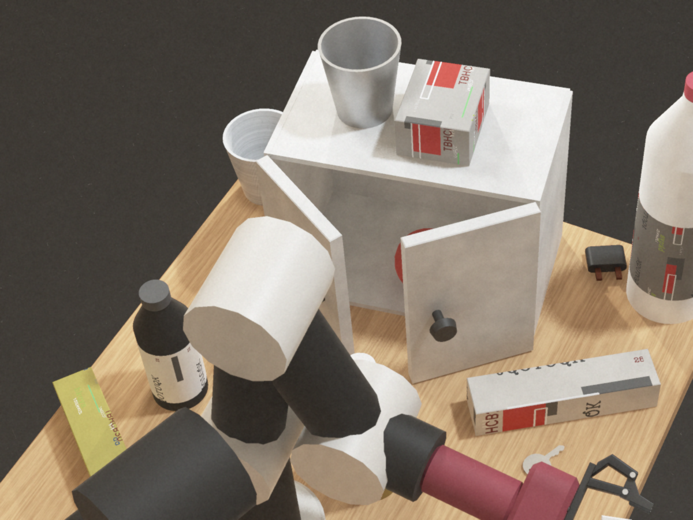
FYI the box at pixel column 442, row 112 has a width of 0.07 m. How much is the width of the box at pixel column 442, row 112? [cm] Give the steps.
True size = 7.0 cm (as stated)
There's nothing to calculate: the width is 7.0 cm.
